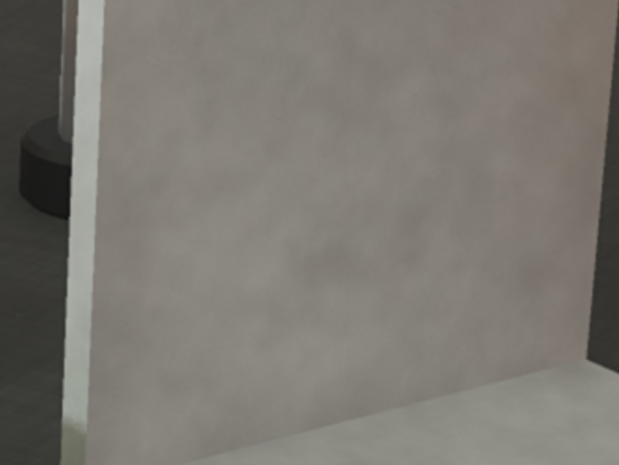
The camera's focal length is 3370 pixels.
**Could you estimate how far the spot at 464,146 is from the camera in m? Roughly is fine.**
Somewhere near 1.5 meters.

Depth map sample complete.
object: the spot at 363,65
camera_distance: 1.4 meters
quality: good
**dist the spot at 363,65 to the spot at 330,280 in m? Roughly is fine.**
0.1 meters

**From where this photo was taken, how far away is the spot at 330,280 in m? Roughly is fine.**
The camera is 1.4 meters from the spot at 330,280.

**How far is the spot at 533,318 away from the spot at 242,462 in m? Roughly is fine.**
It comes to 0.2 meters.

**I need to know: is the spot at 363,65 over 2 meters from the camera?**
no

